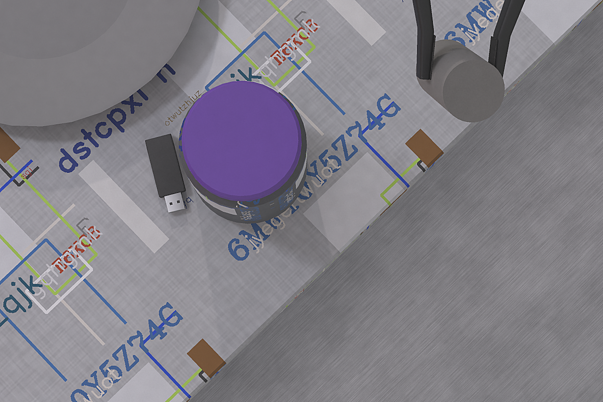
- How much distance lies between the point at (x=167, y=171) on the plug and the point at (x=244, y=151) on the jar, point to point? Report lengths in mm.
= 140
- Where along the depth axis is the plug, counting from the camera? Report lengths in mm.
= 1213
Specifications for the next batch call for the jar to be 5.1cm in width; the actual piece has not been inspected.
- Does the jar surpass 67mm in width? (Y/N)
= Y.
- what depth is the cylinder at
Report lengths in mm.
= 860
